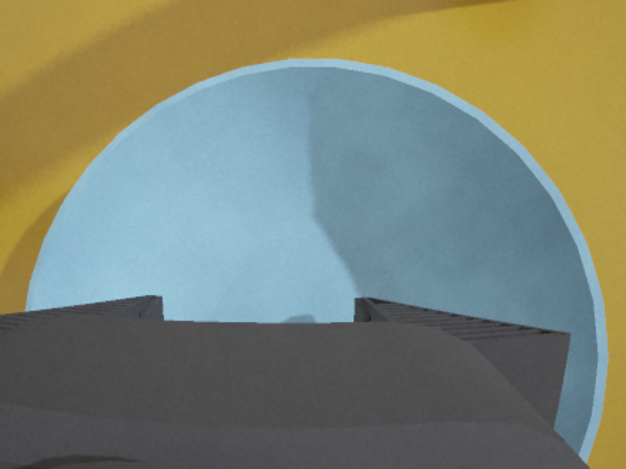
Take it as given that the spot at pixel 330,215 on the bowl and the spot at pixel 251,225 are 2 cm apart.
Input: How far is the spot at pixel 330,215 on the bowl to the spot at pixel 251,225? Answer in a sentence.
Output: As the crow flies, the spot at pixel 330,215 on the bowl to the spot at pixel 251,225 is 2 cm.
